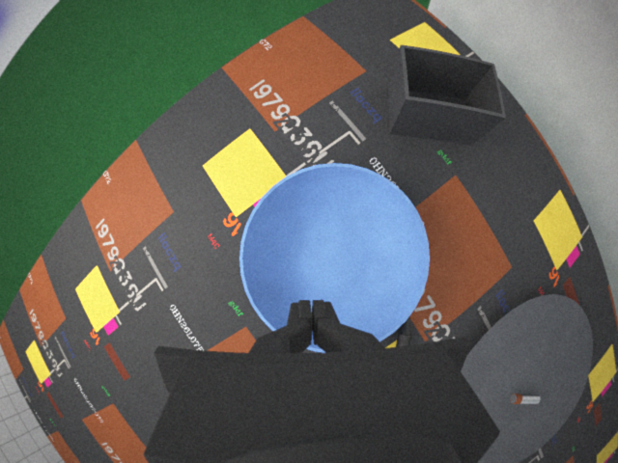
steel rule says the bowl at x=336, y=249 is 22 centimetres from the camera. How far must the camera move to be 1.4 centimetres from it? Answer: 20.6 centimetres
